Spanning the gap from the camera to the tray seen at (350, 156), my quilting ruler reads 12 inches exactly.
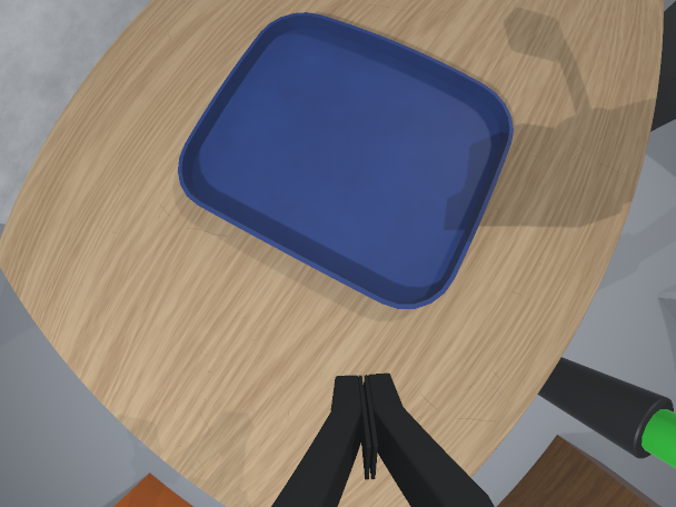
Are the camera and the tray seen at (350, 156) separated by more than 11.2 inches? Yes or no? Yes.
